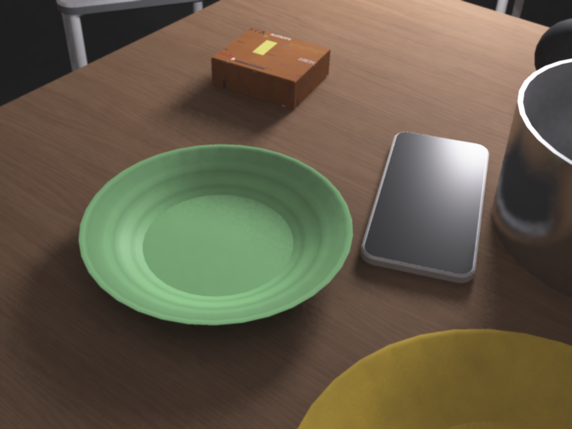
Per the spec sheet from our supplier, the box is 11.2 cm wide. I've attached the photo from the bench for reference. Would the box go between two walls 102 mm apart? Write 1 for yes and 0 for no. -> 0
